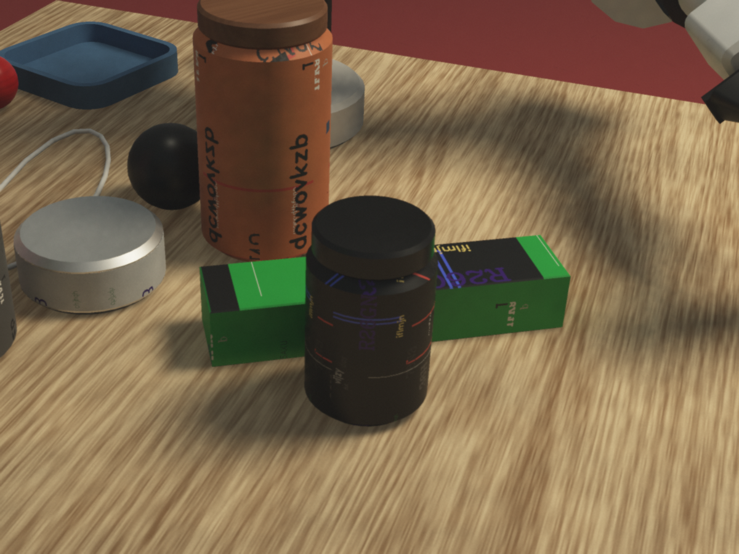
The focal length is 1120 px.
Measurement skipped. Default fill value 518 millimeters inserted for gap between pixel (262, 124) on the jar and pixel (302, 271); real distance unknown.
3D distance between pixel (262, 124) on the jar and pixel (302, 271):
89 millimeters
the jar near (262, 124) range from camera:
633 millimeters
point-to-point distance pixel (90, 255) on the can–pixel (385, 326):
195 millimeters
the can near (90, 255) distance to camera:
623 millimeters
